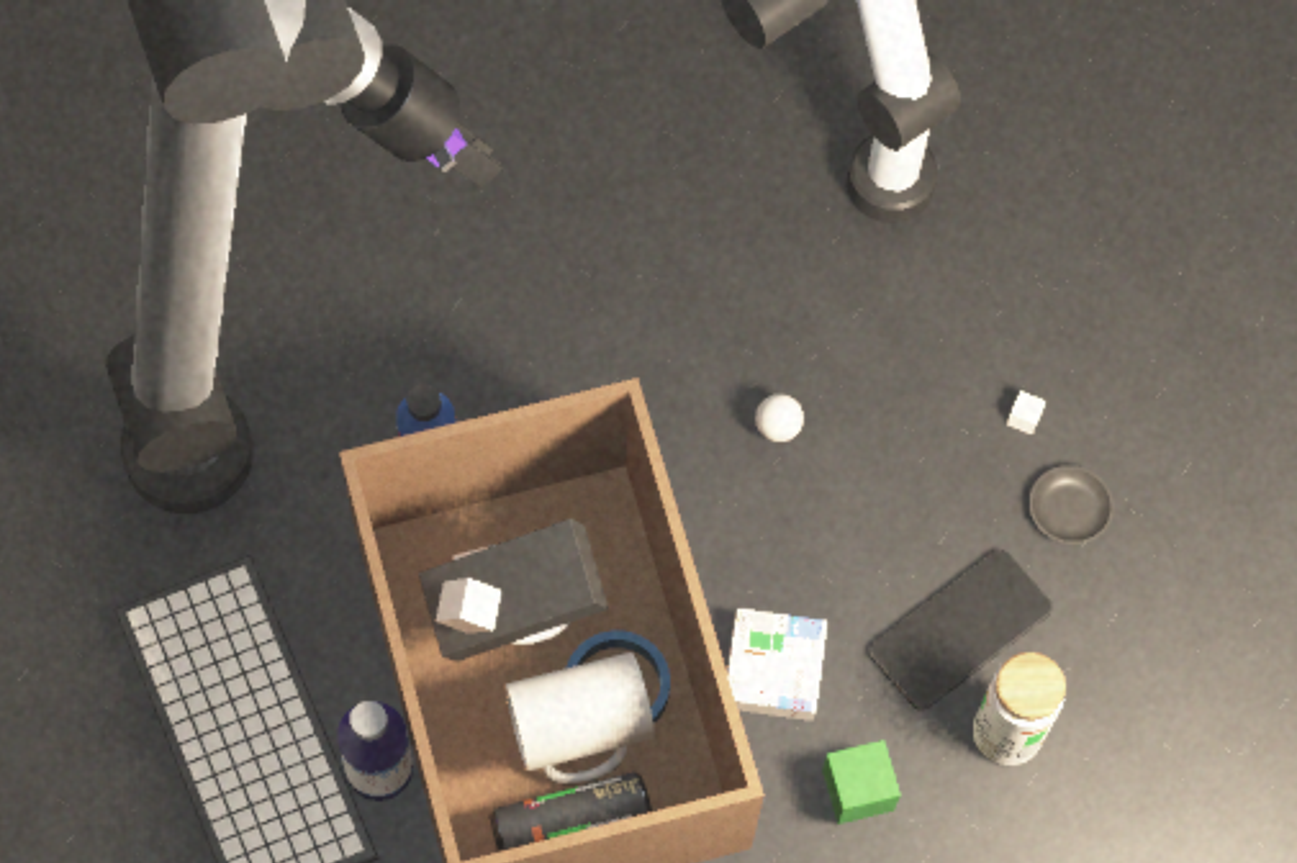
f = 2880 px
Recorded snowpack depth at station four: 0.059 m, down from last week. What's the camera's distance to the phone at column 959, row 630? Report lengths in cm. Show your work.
Physical size ≈ 15.7 cm
Edges: (892, 681), (1029, 576)
Size in pixels = sqrt((1029 - 892)^2 + (681 - 576)^2) = 173 px
Distance from the camera = focal length * physical size / size in pixels = 2880 * 15.7 / 173 = 261.4 cm
